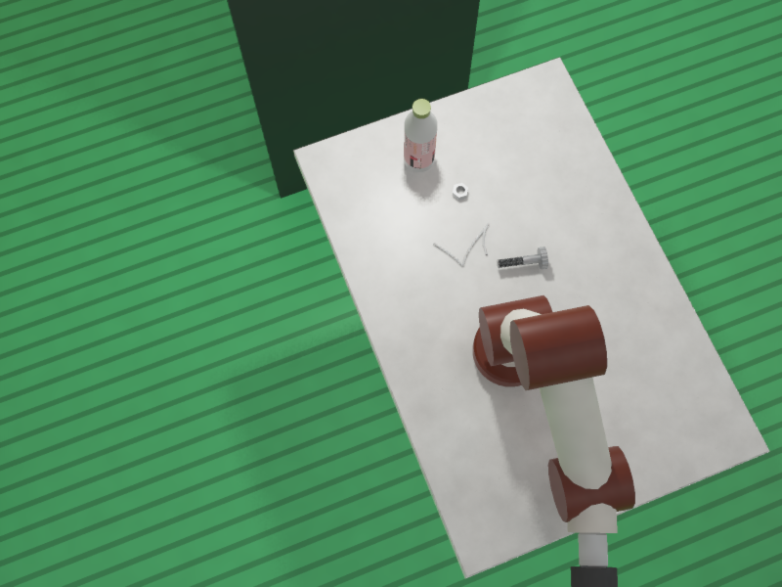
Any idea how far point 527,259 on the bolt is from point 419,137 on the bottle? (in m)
0.28 metres
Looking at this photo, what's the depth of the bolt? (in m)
1.6 metres
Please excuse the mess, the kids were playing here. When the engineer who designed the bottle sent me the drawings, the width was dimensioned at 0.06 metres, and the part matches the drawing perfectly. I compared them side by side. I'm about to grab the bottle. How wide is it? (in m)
0.06 metres
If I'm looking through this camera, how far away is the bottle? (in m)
1.67 metres
